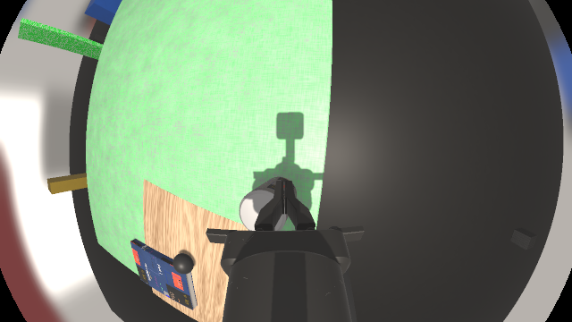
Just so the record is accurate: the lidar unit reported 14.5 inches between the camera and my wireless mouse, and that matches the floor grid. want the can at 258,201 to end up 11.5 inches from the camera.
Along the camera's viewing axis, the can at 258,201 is 9.4 inches out.
